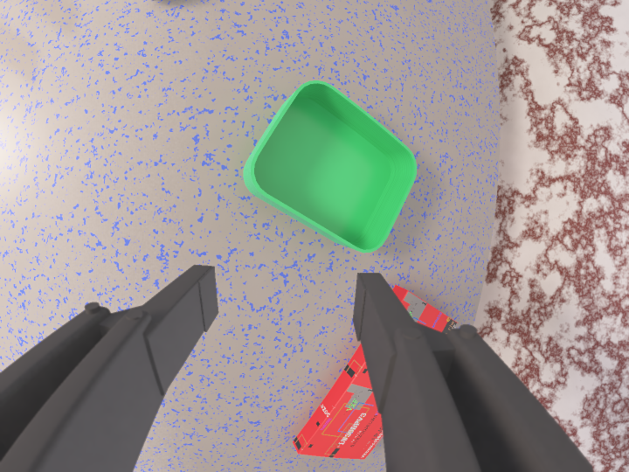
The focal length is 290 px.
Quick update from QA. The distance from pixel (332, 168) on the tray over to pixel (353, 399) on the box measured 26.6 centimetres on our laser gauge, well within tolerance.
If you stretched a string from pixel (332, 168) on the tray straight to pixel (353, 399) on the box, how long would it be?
26.6 centimetres.
